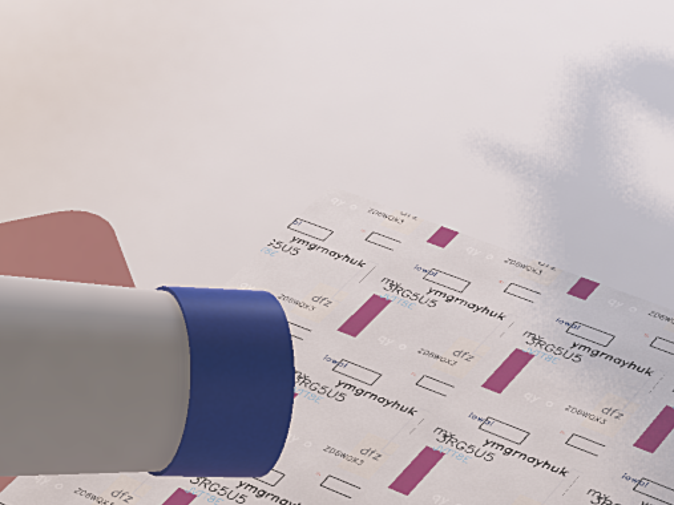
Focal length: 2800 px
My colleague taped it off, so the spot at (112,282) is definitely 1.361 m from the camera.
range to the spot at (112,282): 1.361 m
